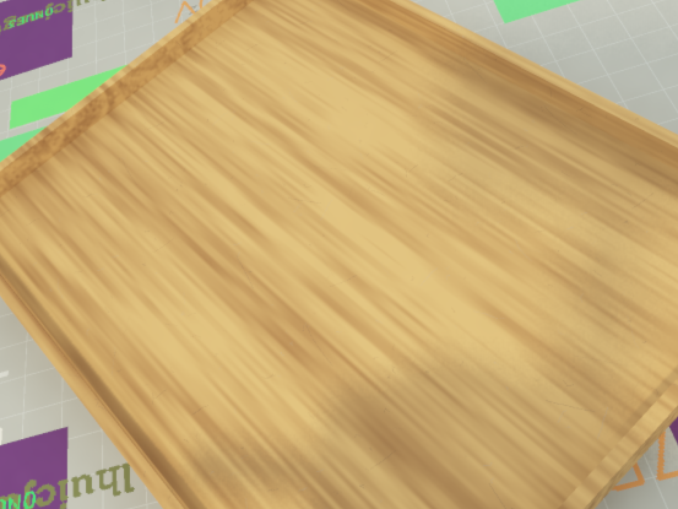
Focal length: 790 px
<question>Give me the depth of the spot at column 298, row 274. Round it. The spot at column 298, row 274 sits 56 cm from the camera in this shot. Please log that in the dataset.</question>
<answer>56 cm.</answer>
